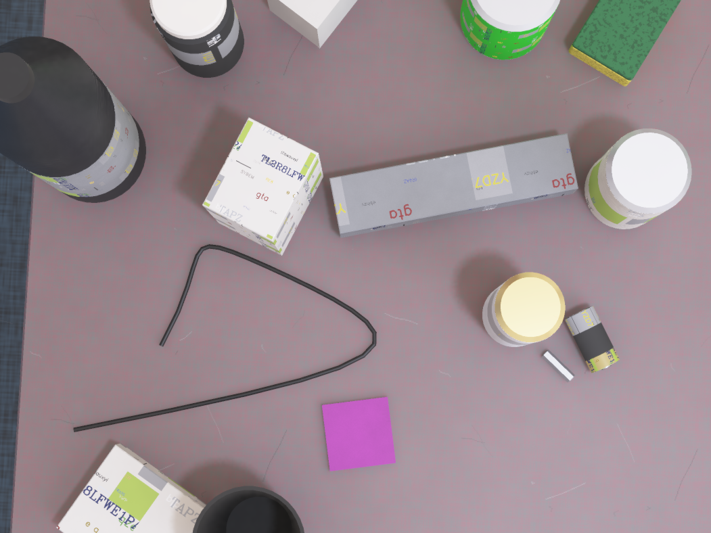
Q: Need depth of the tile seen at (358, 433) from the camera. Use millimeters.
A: 1248
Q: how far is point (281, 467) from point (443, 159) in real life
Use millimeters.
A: 289
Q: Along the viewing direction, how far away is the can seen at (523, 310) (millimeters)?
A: 1125
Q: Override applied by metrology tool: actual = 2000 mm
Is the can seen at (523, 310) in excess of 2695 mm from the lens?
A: No.
